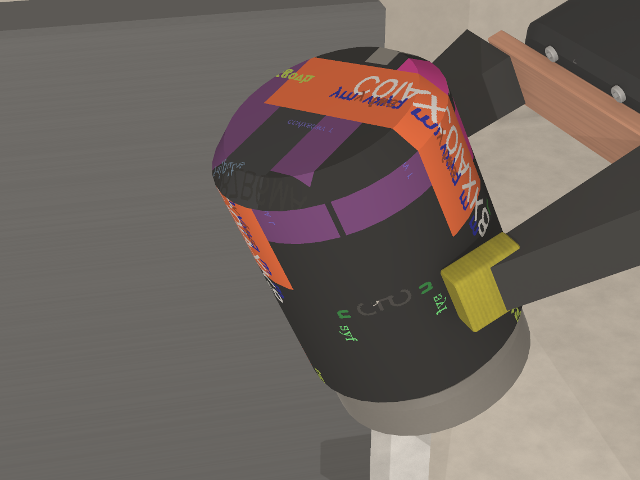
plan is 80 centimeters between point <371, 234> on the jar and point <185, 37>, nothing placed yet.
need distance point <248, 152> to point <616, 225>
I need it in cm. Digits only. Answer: 9.7
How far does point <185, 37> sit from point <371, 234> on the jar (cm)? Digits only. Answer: 57.6
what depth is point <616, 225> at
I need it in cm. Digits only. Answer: 33.2
